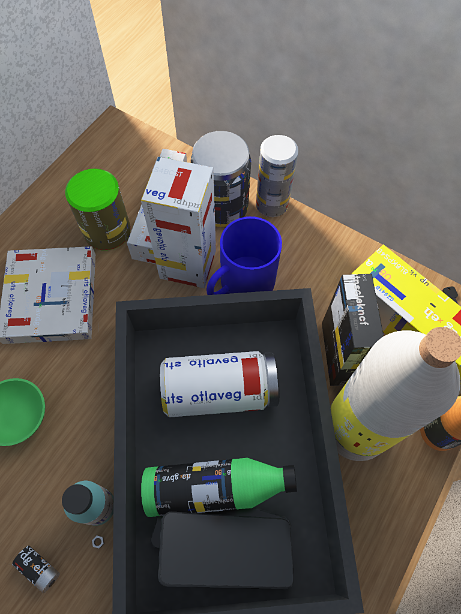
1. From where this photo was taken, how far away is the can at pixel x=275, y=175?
74.5 cm
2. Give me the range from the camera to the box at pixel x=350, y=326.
60.1 cm
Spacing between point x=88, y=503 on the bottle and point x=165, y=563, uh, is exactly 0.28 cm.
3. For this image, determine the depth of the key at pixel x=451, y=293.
78.3 cm
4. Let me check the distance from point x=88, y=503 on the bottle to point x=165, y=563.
Roughly 10.7 cm. The 0.28 cm figure must have the wrong number or unit.
